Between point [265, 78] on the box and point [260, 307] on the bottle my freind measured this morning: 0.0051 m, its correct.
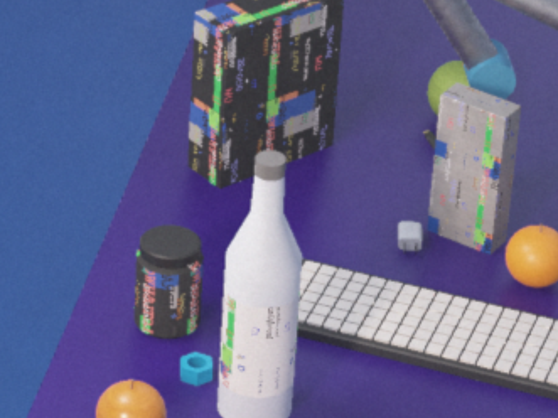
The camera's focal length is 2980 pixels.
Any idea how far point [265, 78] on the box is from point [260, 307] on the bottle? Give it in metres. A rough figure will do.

I think there's been a mix-up: it looks like 0.5 m, not 0.0051 m.

